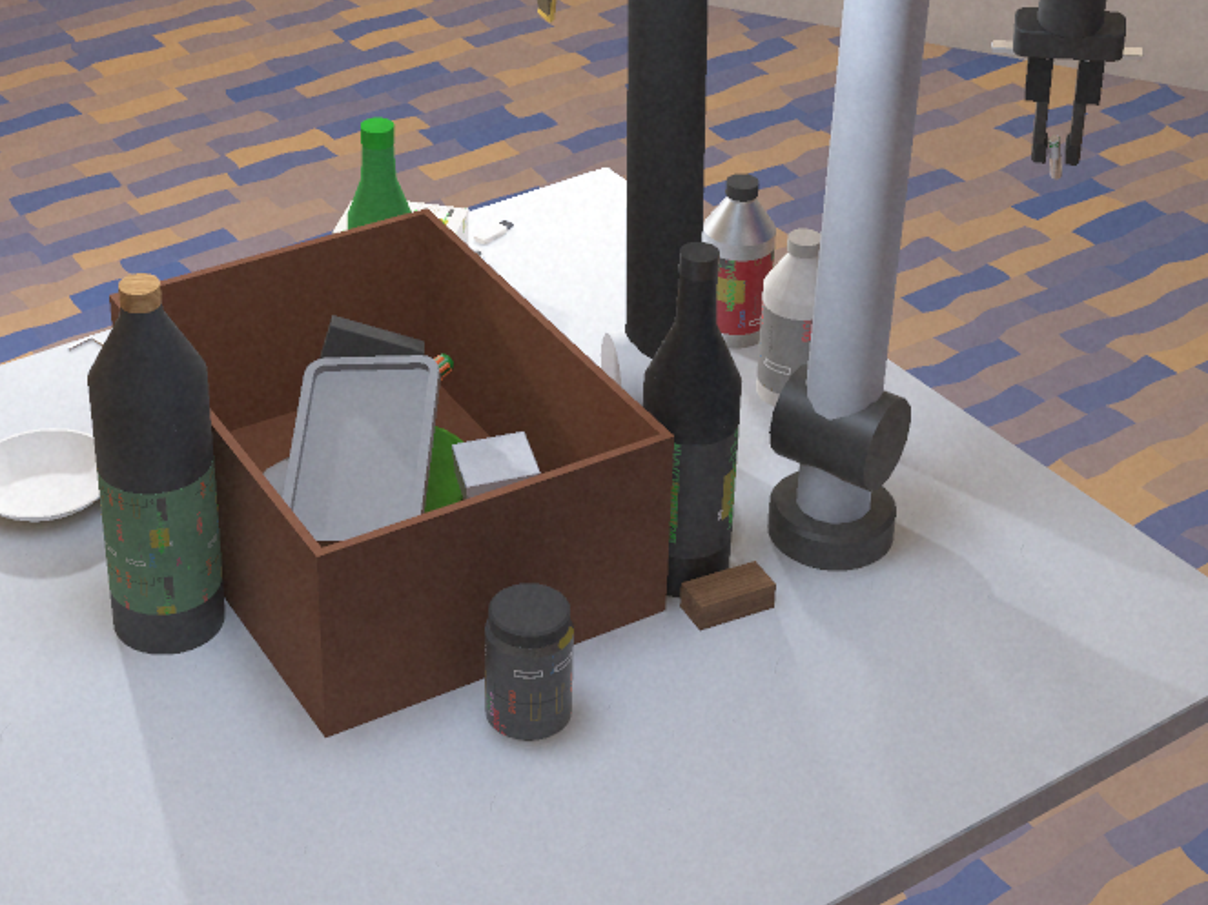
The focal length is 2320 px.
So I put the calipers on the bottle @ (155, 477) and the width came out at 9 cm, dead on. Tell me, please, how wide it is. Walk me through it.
Physical size = 9.0 cm, as given
There's nothing to calculate: the width is 9.0 cm.
